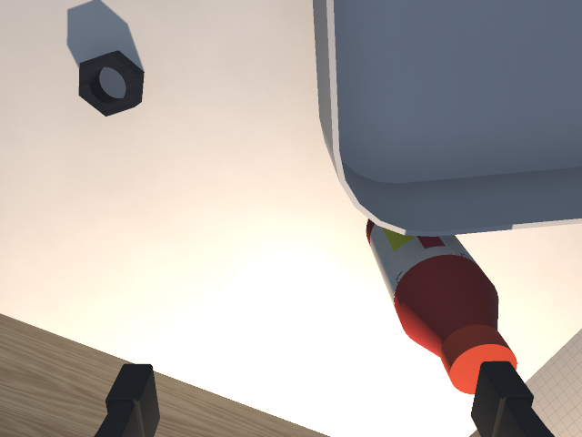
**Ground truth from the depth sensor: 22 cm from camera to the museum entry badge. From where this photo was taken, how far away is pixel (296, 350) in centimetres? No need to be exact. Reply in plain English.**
Around 37 cm.

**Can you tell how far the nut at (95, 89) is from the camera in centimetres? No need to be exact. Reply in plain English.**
27 cm from the camera.

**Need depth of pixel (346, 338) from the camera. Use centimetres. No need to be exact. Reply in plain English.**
Approximately 37 cm.

